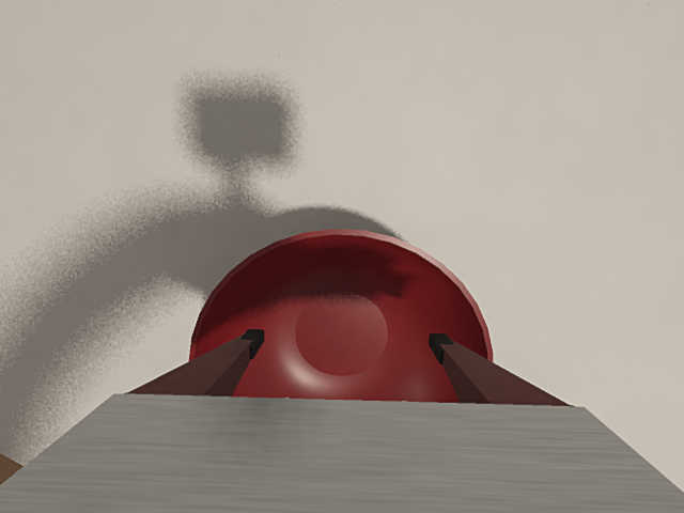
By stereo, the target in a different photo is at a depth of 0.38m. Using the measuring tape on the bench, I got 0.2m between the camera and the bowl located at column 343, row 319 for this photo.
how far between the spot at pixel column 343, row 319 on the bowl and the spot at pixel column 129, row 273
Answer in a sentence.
It comes to 0.159m.
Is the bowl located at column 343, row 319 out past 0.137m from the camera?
yes
